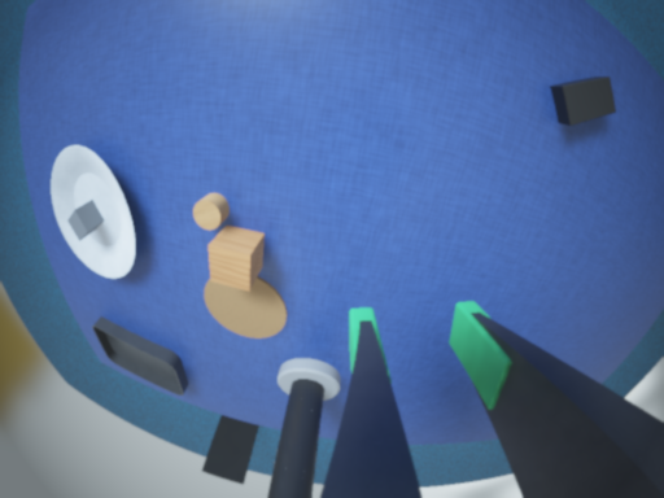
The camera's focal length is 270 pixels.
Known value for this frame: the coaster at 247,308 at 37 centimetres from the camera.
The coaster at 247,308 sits 37 centimetres from the camera.
